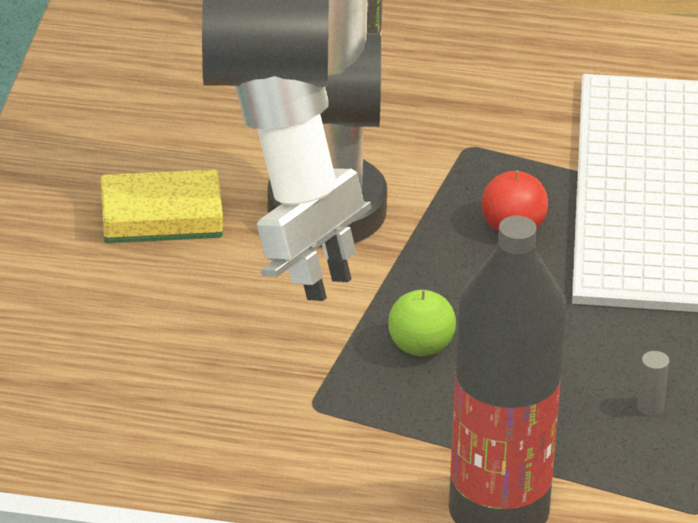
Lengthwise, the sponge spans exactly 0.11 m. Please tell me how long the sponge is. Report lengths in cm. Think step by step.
Actual size ≈ 11.0 cm, as given
Answer: 11.0 cm
